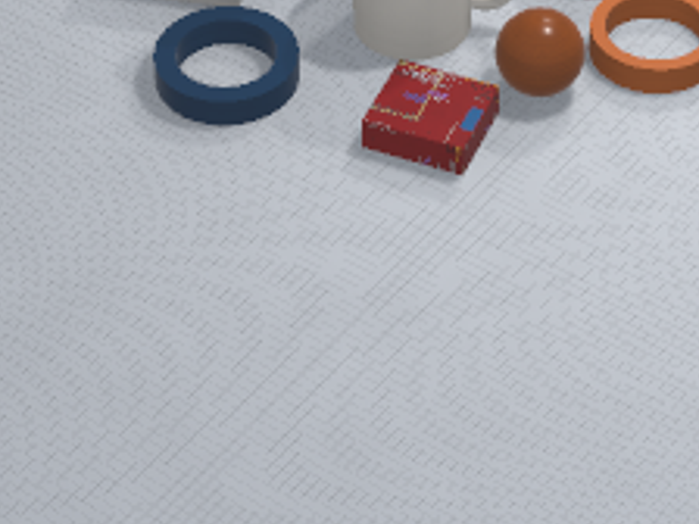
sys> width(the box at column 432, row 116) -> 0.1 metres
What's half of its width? Going by the figure you gave, it's 0.05 metres.
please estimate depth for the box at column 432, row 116 The range from the camera to the box at column 432, row 116 is 2.34 metres.
